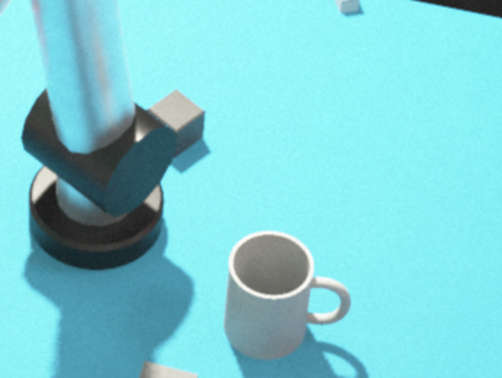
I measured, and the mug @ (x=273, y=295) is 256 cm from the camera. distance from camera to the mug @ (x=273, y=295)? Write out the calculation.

Distance ≈ 256.0 cm (from the question)
There's nothing to calculate: the depth is 256.0 cm.
